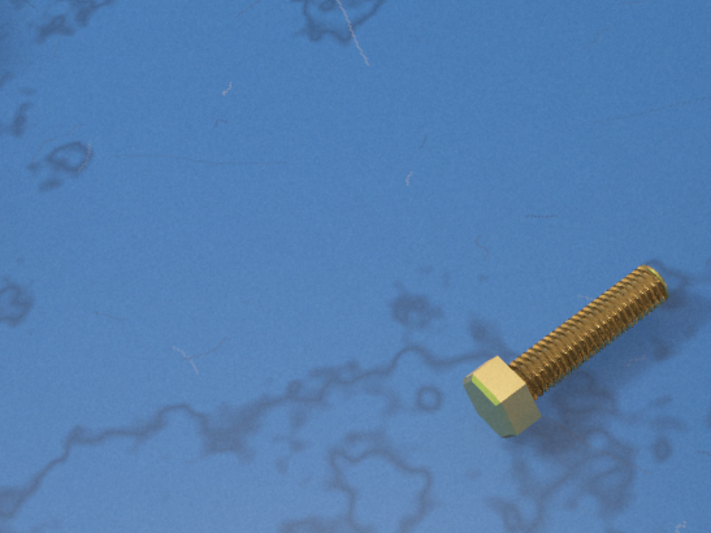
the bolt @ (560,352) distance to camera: 19.7cm
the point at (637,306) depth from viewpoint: 20.1cm
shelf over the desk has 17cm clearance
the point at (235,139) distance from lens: 25.2cm
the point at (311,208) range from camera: 23.8cm
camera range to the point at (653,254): 21.7cm
